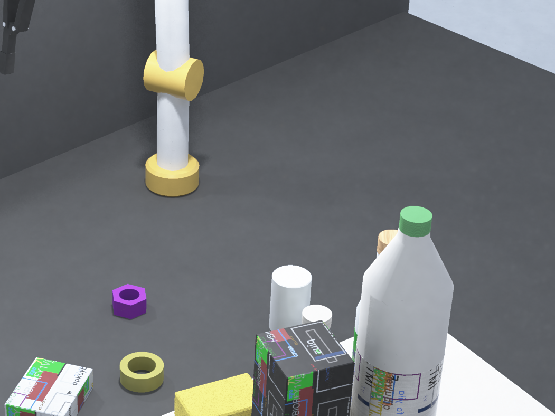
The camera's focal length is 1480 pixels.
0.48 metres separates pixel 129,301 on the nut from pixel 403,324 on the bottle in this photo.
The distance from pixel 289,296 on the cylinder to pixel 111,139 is 0.56 metres.
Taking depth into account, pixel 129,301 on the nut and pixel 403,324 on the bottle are 0.48 metres apart.
